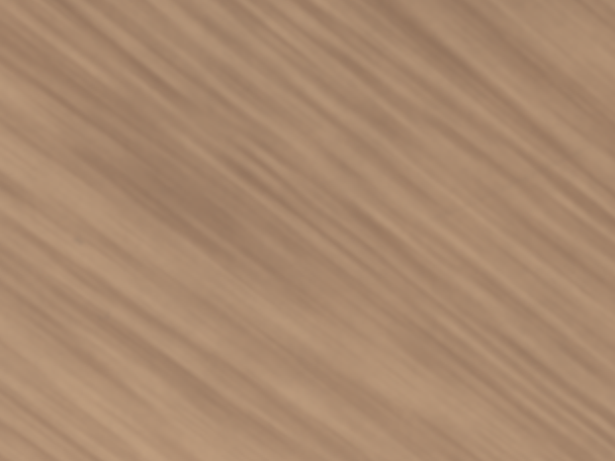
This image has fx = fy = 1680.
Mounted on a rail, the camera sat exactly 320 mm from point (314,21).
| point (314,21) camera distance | 320 mm |
